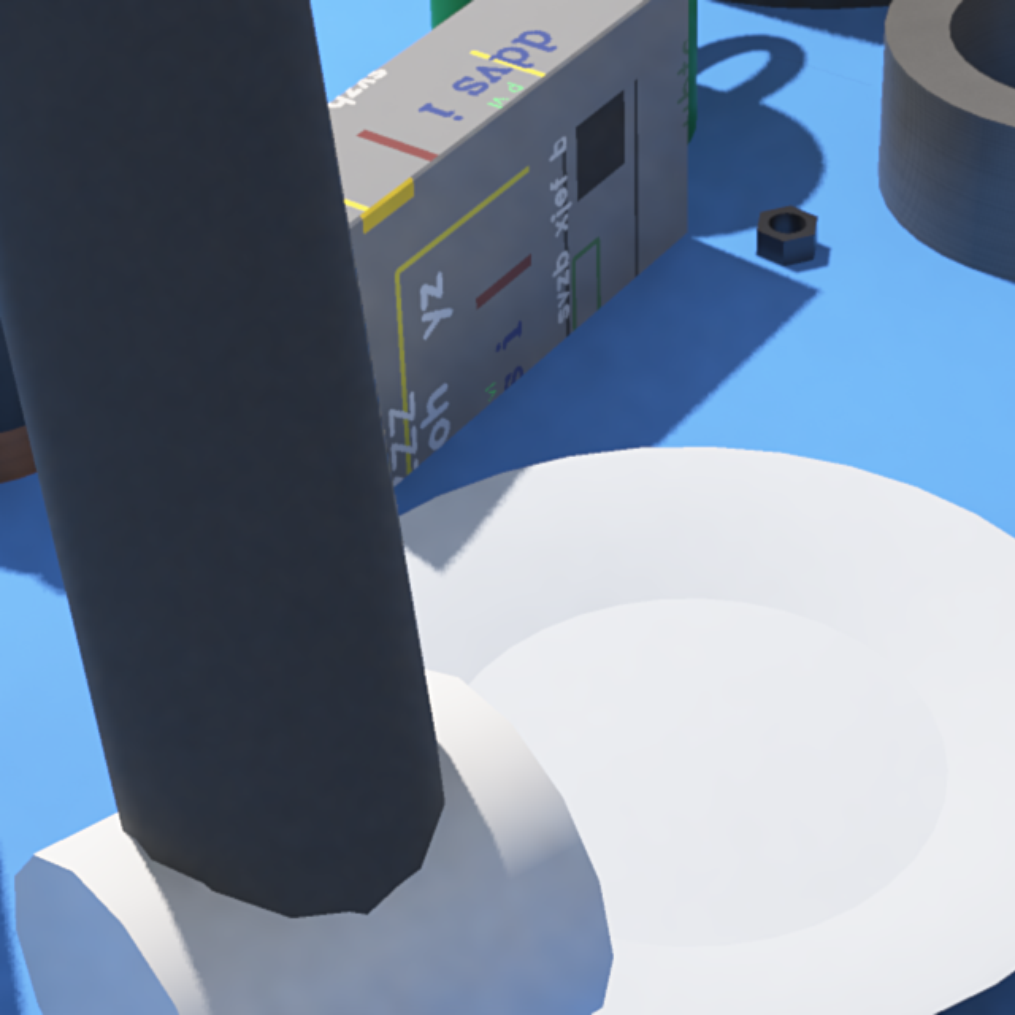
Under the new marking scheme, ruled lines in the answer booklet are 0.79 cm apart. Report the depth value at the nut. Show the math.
Physical span ≈ 1.6 cm
Edge pixels: (757, 236), (815, 236)
Span in pixels = 815 - 757 = 58 px
Focal length ≈ 3130 px
Depth = focal length · physical span / span in pixels = 3130 · 1.6 / 58 = 86.3 cm
